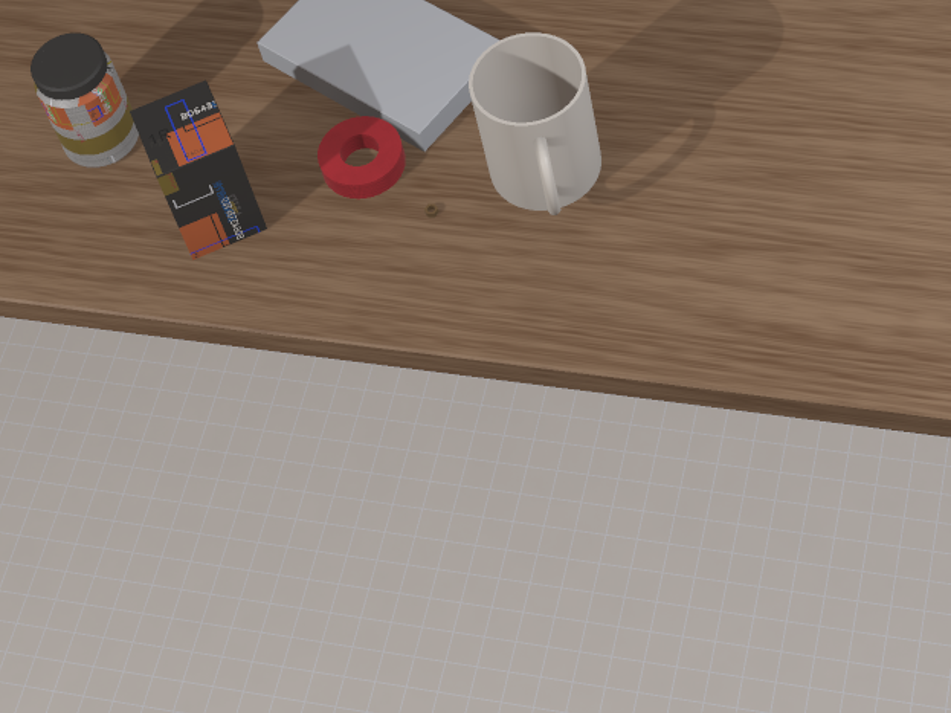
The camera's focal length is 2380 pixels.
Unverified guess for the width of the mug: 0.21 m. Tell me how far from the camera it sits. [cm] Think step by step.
Real size ~ 8.7 cm
Edge pixels: (481, 138), (592, 110)
Size in pixels = sqrt((592 - 481)**2 + (138 - 110)**2) = 114 px
Distance = focal length * real size / size in pixels = 2380 * 8.7 / 114 = 181.6 cm
